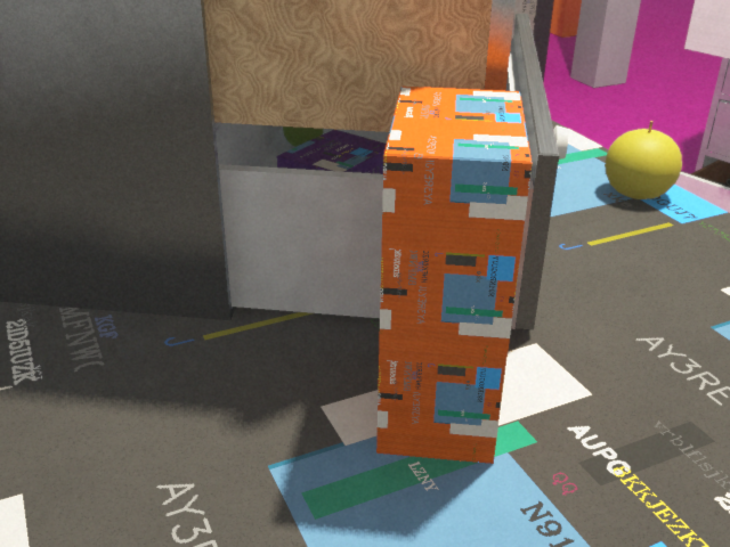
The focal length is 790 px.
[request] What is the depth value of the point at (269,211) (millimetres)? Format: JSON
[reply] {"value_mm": 499}
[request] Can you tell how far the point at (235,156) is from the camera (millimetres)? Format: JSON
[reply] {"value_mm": 667}
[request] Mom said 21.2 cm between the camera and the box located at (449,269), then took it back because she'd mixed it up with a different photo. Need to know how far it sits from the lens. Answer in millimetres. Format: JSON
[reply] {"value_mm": 362}
